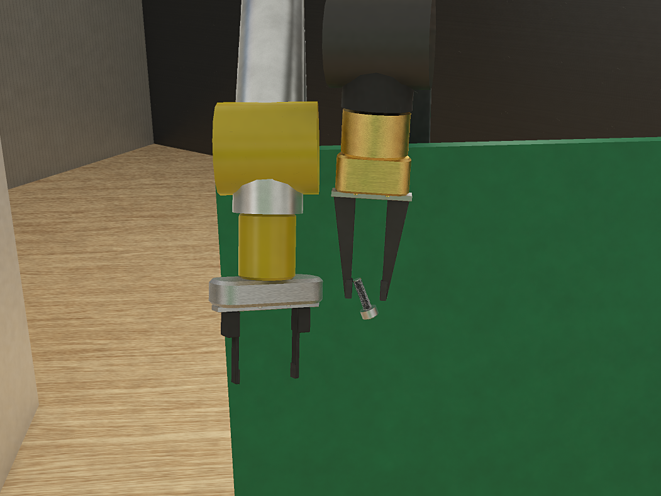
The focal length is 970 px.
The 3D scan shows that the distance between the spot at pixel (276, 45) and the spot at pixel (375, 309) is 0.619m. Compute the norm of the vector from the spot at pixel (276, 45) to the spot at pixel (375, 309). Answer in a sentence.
The straight-line distance between the spot at pixel (276, 45) and the spot at pixel (375, 309) is 0.619m.
